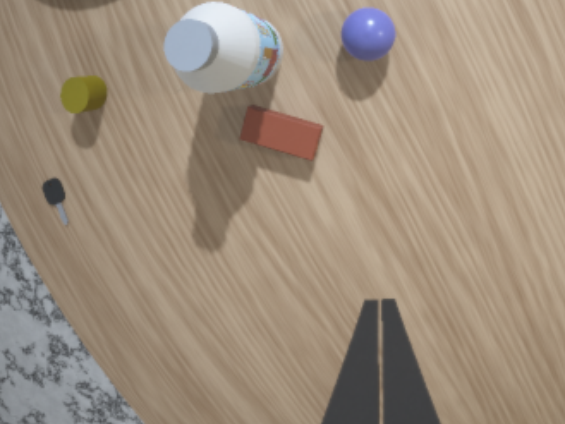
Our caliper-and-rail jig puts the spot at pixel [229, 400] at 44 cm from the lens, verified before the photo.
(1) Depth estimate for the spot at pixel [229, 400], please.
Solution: 44 cm
